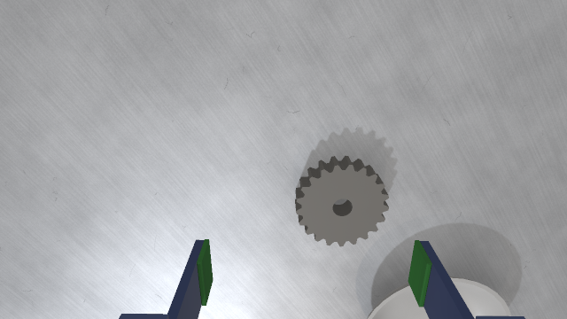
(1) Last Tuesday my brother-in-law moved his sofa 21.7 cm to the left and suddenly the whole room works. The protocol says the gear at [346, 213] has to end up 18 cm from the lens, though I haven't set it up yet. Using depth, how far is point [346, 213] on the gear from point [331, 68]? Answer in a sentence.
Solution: A string stretched from point [346, 213] on the gear to point [331, 68] would measure 9.2 cm.
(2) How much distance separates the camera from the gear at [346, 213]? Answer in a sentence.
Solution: The distance from the camera to the gear at [346, 213] is 23.6 cm.
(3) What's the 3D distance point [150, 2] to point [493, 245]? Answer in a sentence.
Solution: A straight line from point [150, 2] to point [493, 245] would be 27.6 cm long.
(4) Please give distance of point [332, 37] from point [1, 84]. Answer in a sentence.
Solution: From point [332, 37] to point [1, 84] it is 19.4 cm.
